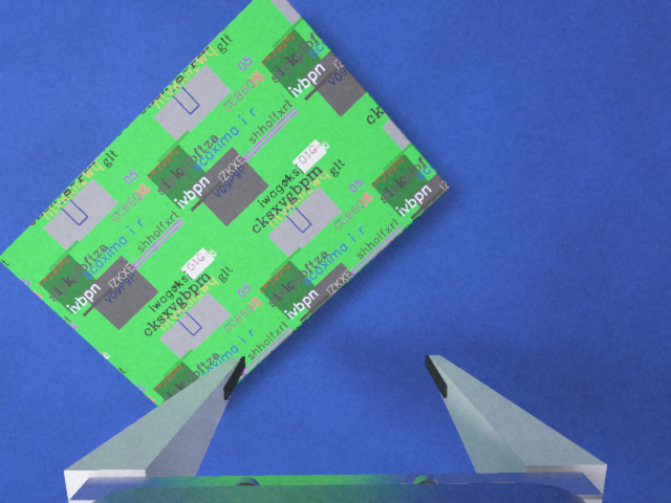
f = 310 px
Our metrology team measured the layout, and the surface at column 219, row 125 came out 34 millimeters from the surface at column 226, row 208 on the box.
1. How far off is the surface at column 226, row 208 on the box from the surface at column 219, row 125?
34 millimeters
